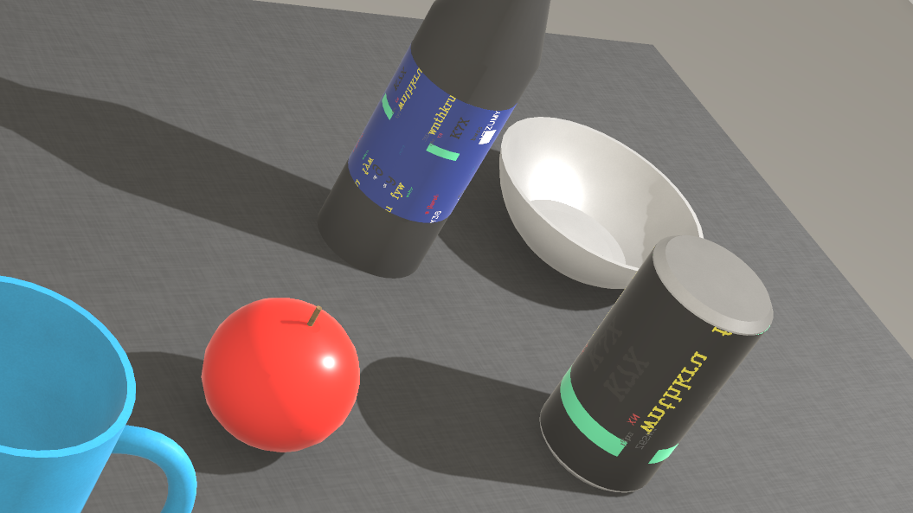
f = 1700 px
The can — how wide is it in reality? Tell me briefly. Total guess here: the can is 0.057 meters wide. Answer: The can: about 0.065 meters.
